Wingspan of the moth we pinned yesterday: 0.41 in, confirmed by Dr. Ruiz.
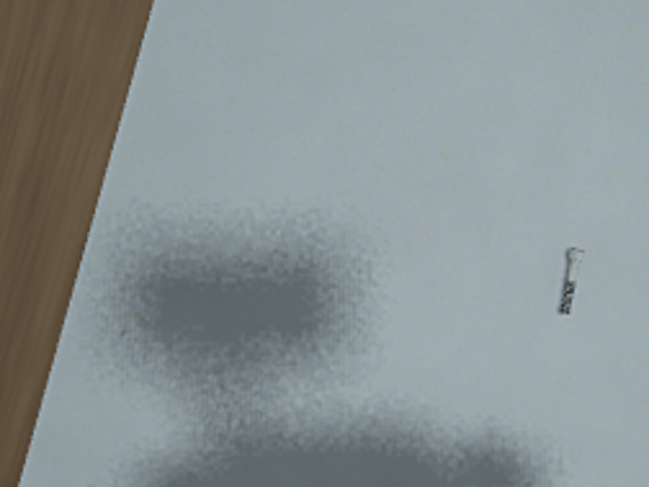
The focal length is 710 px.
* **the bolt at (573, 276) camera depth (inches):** 8
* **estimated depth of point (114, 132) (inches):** 9
